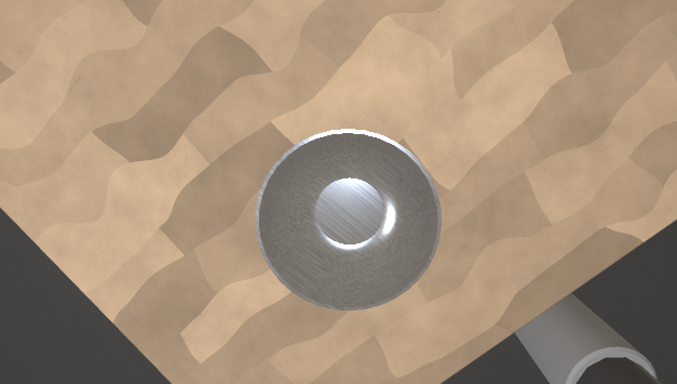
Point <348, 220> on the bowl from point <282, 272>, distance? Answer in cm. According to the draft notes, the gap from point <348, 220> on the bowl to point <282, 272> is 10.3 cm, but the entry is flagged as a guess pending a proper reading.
7.7

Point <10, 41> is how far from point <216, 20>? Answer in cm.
17.7

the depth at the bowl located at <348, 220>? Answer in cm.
43

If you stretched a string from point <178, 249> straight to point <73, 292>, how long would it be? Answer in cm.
86.7

